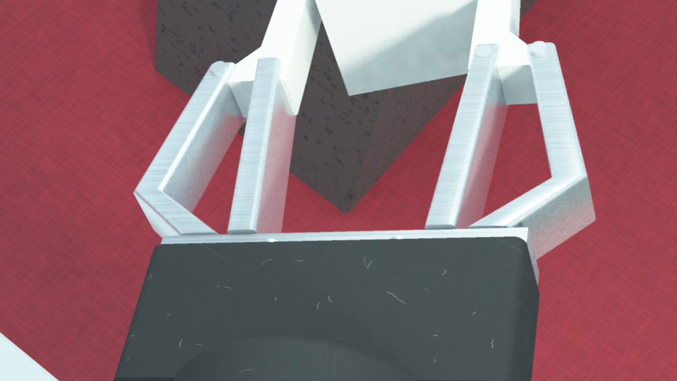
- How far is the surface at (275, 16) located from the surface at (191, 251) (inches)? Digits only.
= 4
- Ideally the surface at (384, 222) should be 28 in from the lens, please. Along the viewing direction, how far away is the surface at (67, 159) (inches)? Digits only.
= 64
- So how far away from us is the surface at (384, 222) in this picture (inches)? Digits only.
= 64
